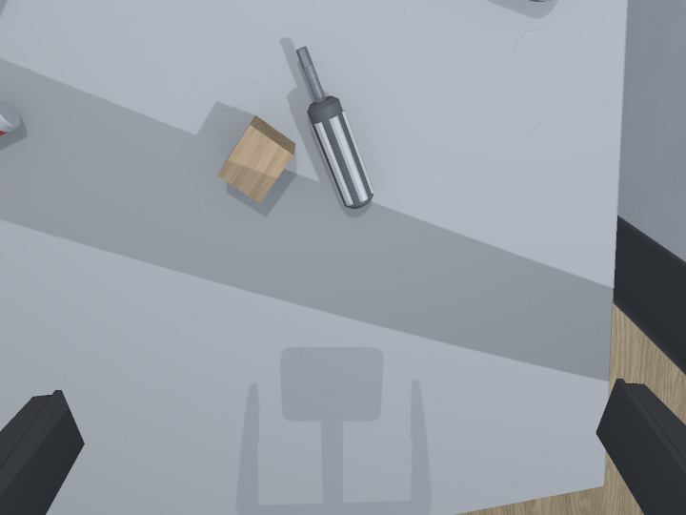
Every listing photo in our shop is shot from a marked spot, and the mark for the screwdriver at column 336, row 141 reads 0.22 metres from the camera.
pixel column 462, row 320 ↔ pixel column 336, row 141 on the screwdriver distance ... 0.144 metres.
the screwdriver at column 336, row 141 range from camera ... 0.22 metres.
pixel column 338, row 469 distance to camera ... 0.356 metres.
